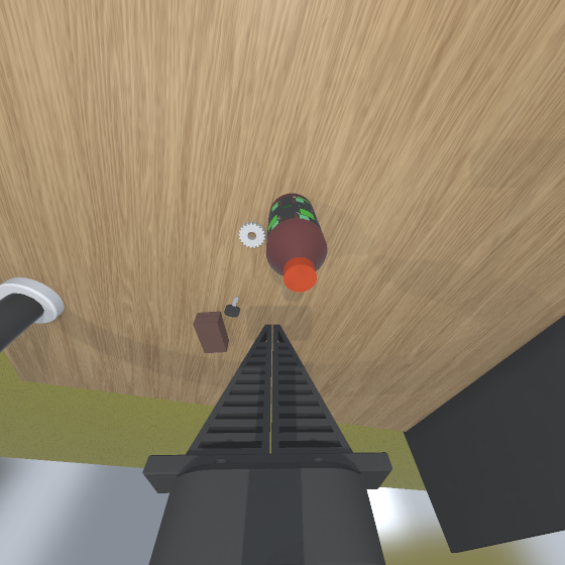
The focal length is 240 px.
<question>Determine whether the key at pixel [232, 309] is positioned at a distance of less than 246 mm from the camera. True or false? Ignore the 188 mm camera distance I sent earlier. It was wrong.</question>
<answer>false</answer>
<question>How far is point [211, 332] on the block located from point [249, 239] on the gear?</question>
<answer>approx. 195 mm</answer>
